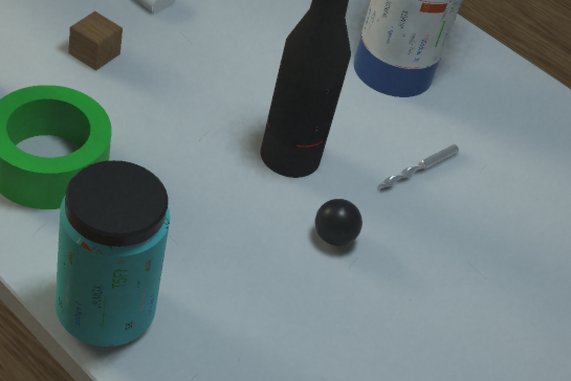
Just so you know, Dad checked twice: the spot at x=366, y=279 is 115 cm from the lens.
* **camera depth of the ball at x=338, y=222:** 114 cm
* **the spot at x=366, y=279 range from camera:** 115 cm
